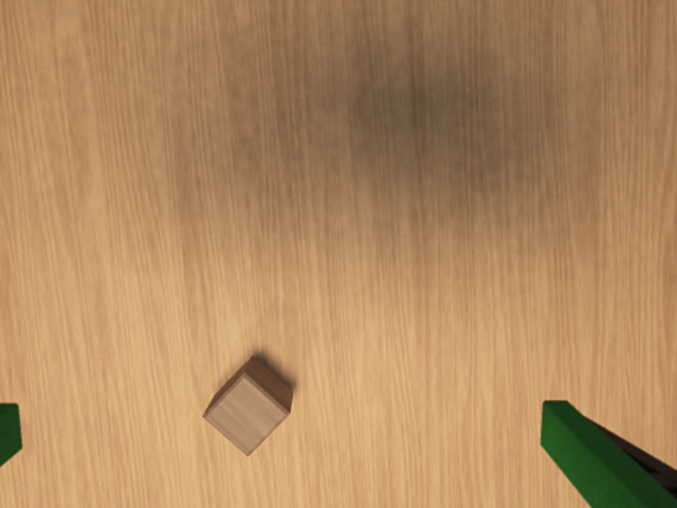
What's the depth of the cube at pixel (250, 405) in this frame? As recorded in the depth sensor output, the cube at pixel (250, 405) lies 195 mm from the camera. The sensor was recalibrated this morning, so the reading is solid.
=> 195 mm
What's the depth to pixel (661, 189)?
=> 218 mm
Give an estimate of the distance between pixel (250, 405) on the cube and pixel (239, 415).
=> 6 mm
